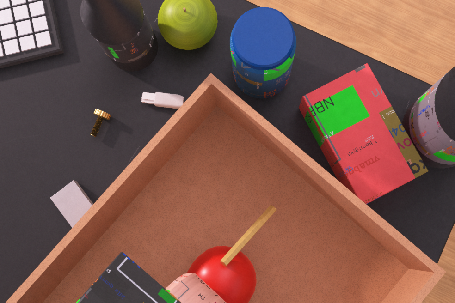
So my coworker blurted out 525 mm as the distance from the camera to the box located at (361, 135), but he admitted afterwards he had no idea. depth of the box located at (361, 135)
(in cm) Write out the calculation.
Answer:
Physical size ≈ 9.2 cm
Endpoints: (324, 155), (397, 116)
Size in the image = √((397 - 324)² + (155 - 116)²) = 83 px
Focal length ≈ 730 px
Depth = focal length × physical size / size in the image = 730 × 9.2 / 83 = 80.9 cm
